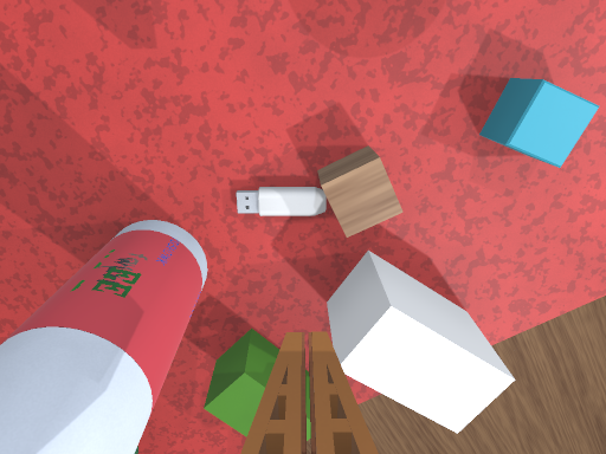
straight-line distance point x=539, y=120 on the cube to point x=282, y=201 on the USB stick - 128 mm
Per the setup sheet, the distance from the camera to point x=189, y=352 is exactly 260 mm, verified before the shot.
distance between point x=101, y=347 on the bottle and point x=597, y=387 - 1445 mm
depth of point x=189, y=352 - 260 mm
